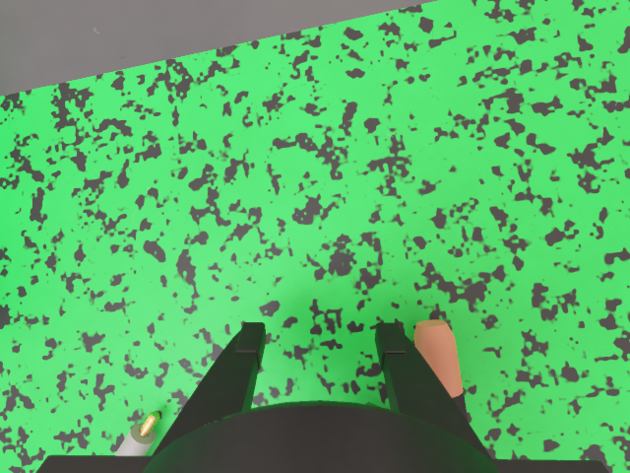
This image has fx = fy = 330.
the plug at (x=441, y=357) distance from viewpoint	13.7 cm.
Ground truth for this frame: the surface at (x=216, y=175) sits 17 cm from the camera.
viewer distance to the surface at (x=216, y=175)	17 cm.
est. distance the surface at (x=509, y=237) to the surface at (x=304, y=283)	10 cm.
